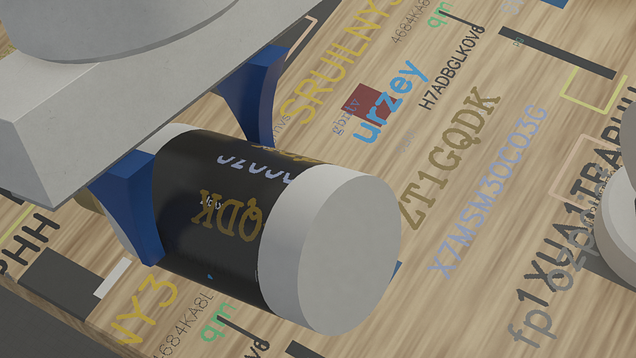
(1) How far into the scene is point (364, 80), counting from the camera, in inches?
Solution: 31.9
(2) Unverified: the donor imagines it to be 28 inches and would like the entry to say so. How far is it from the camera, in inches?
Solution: 31.9
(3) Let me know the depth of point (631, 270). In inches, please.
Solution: 26.8
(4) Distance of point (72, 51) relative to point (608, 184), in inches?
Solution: 20.9
